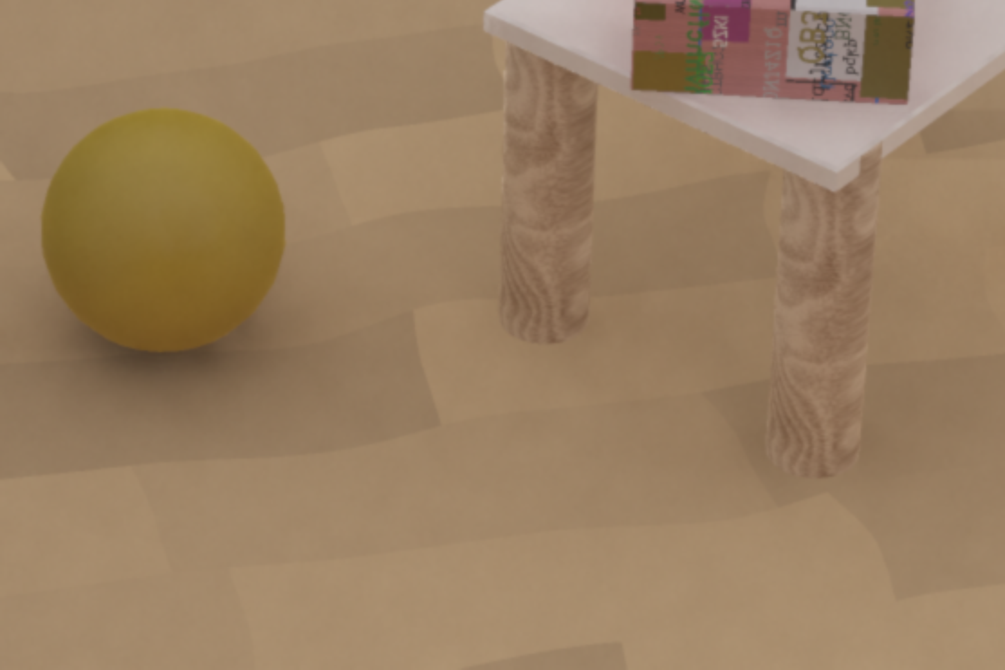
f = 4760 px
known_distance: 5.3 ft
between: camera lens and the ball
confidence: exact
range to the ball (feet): 5.3
